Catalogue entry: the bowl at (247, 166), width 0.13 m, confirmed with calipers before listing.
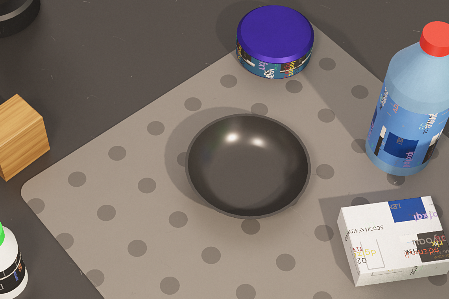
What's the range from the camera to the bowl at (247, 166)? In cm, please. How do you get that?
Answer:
True span = 13.0 cm (as stated)
Opposite edges: (185, 166), (310, 166)
Apparent span = 310 - 185 = 125 px
Focal length: about 860 px
Distance = focal length * true span / apparent span = 860 * 13.0 / 125 = 89.4 cm
